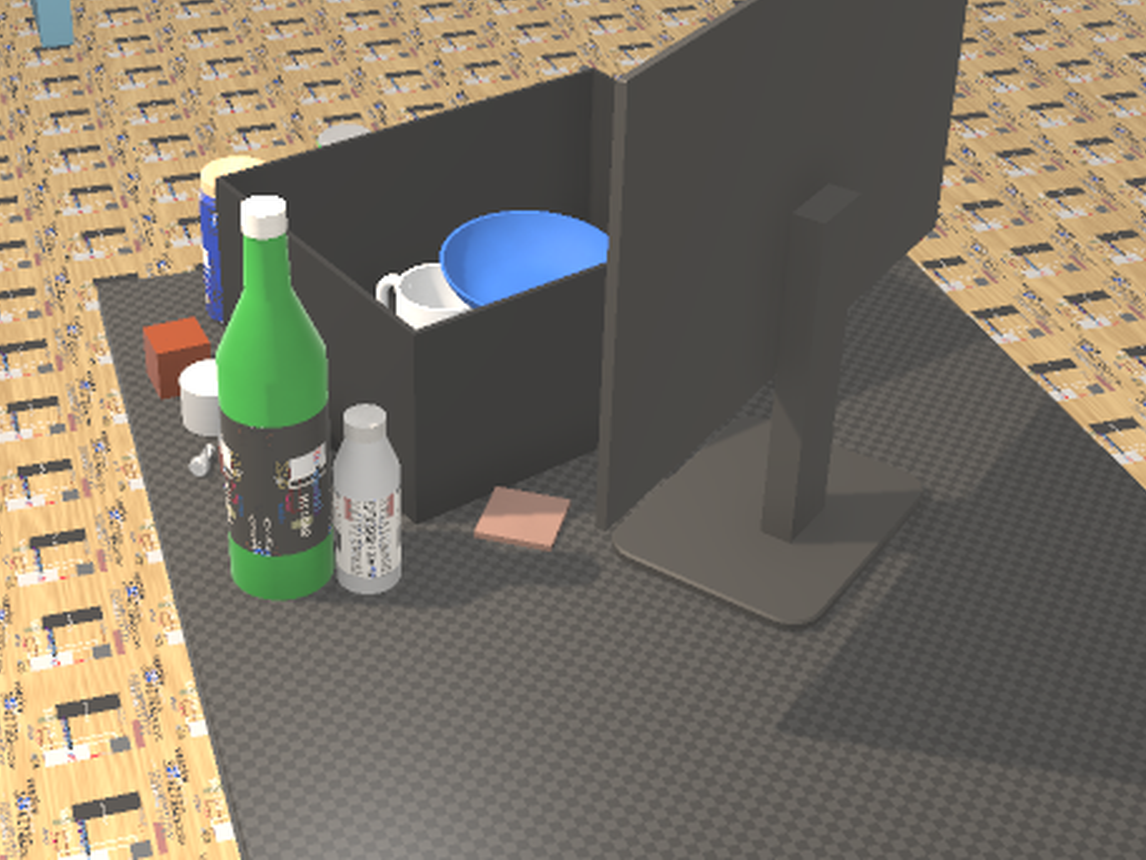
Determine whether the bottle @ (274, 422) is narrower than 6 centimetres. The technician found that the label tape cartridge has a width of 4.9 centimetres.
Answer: no
